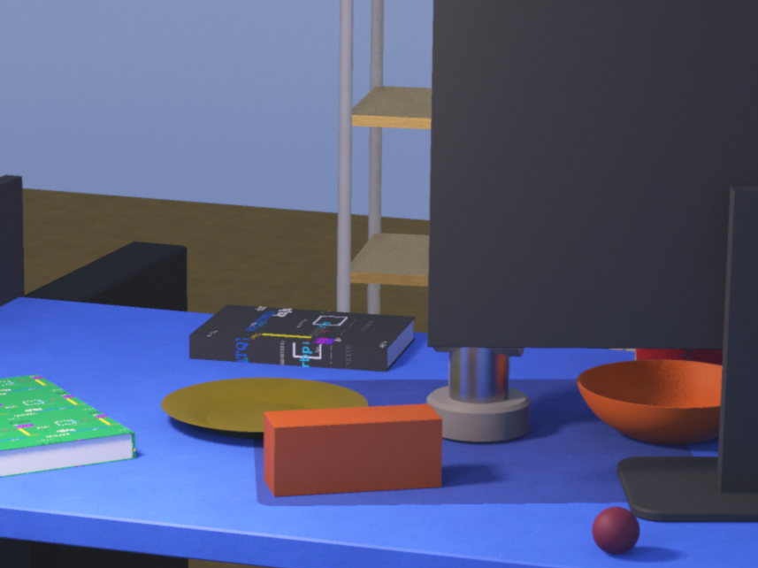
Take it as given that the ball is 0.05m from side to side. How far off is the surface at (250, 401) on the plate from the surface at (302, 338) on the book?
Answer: I get 0.23m.
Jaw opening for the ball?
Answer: No need to estimate: it's 0.05m.
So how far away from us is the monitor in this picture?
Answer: 2.95m from the camera.
